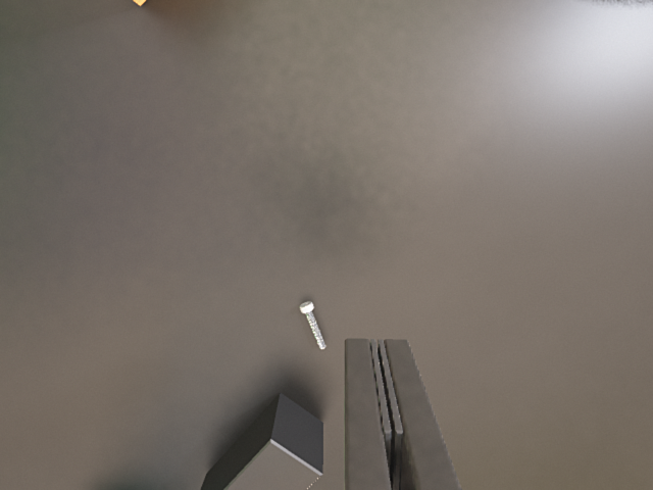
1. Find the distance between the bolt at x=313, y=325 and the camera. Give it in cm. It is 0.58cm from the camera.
0.58cm can't be right. It looks like about 20.7cm.
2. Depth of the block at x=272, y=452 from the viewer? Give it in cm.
about 18.8cm
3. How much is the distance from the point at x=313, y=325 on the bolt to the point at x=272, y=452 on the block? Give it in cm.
about 6.8cm
